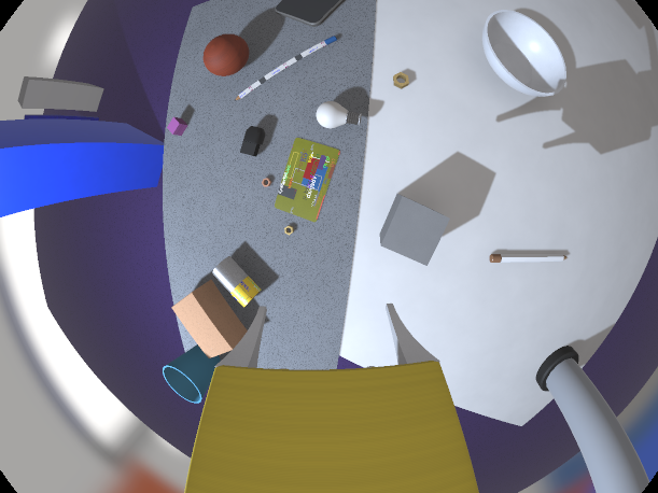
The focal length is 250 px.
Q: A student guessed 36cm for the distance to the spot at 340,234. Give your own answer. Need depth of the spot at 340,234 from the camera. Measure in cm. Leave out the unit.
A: 27.7
